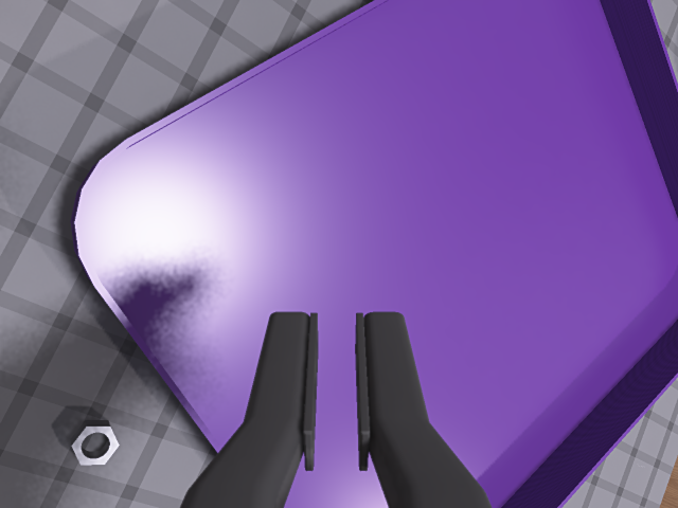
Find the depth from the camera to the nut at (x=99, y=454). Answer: 19.9 cm
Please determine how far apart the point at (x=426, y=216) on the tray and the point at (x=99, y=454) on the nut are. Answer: 15.5 cm
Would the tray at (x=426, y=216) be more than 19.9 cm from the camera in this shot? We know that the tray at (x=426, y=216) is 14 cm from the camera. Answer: No
